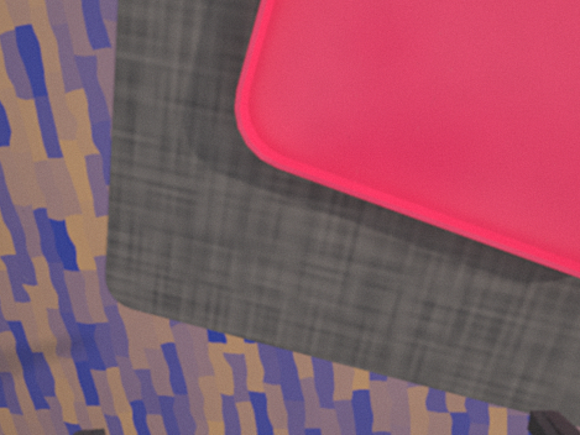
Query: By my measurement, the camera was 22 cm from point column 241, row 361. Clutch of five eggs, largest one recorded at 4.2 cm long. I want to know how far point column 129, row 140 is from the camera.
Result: Around 19.1 cm.
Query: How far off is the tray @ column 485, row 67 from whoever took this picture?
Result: Around 15.5 cm.
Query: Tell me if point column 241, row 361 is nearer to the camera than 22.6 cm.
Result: Yes.
